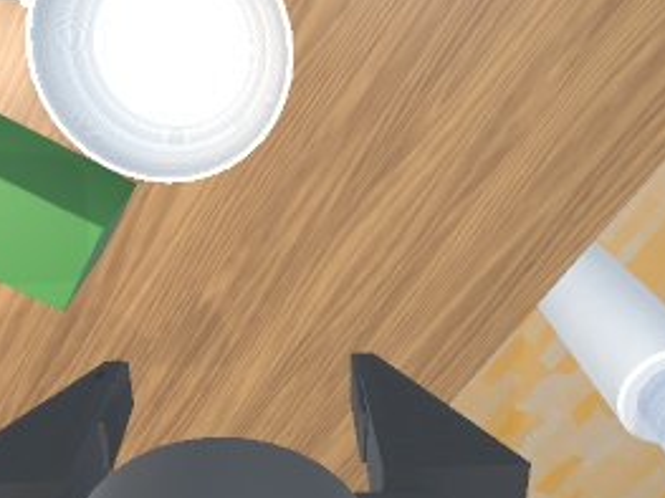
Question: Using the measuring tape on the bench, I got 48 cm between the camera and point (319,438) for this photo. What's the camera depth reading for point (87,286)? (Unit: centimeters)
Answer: 42.3 cm

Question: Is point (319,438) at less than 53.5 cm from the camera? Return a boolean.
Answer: True

